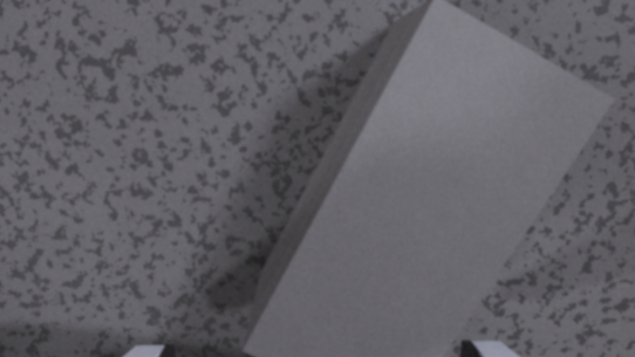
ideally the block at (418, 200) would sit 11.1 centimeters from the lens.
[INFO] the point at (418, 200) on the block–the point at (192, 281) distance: 6.4 centimeters
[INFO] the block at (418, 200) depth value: 6.9 centimeters
